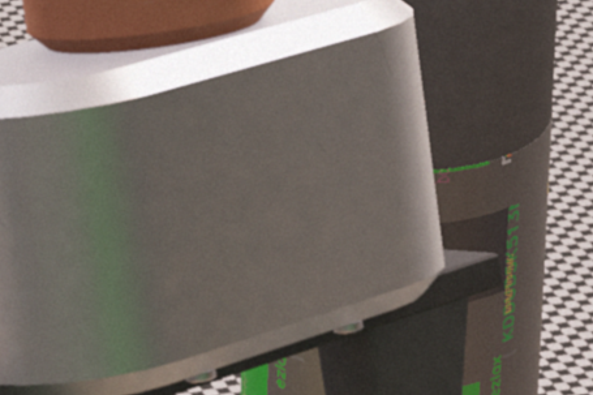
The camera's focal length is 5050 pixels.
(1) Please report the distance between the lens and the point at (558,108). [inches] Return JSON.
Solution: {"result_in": 136.5}
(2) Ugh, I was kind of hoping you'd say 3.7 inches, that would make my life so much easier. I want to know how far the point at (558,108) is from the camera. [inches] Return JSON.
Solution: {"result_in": 136.5}
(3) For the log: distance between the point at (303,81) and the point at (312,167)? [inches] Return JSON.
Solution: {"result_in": 0.6}
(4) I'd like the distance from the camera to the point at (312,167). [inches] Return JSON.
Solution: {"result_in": 32.4}
